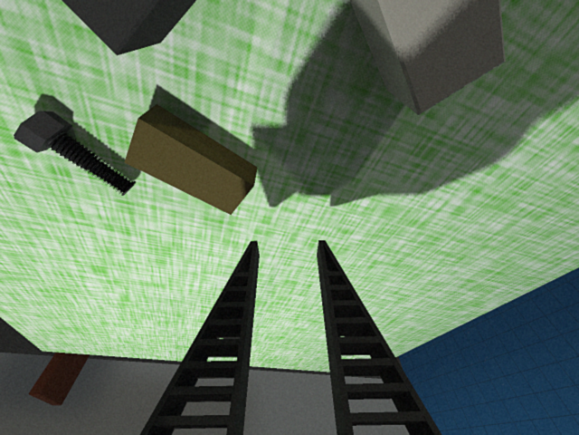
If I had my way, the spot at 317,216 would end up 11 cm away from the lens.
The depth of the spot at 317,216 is 17 cm.
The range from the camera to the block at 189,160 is 11.5 cm.
